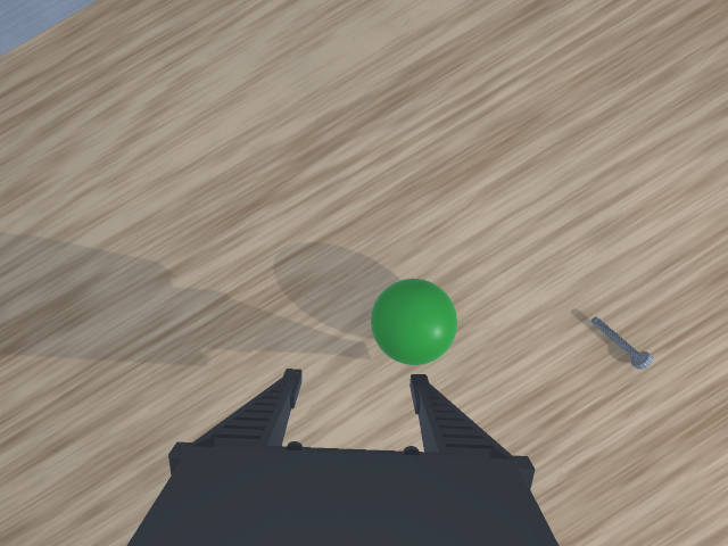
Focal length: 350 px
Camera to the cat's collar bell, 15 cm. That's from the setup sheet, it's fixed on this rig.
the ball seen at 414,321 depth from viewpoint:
14 cm.
